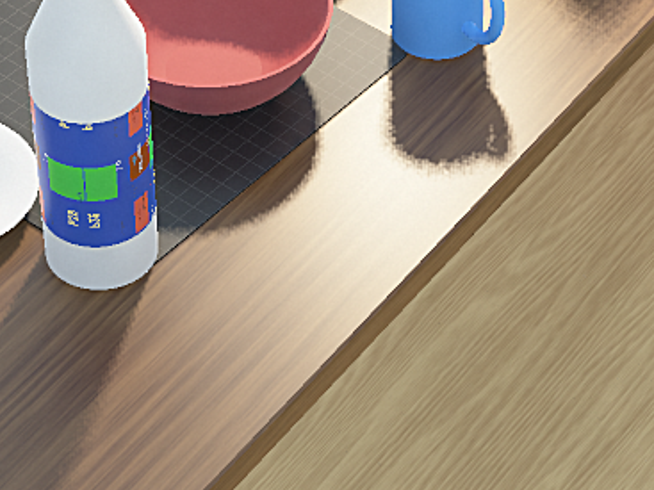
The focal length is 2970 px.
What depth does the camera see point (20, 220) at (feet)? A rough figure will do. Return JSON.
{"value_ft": 7}
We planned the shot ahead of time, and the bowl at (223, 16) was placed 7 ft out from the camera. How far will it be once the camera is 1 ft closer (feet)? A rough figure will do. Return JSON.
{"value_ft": 6}
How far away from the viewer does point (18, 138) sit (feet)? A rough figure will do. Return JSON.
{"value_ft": 7}
